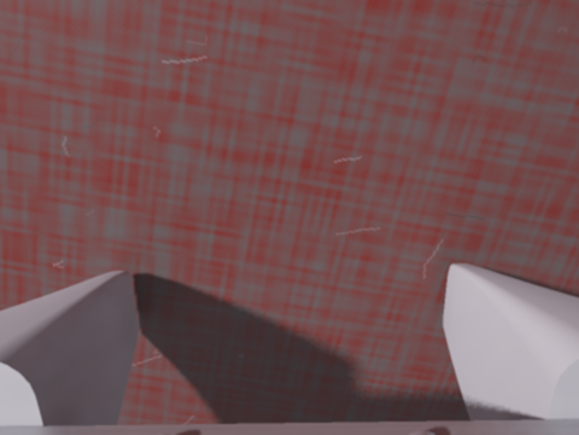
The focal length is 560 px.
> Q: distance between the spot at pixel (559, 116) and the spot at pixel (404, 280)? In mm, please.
48 mm.
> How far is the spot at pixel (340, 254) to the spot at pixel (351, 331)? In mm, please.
21 mm.
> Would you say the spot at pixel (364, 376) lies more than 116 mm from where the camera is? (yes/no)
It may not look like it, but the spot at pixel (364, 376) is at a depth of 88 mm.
No.
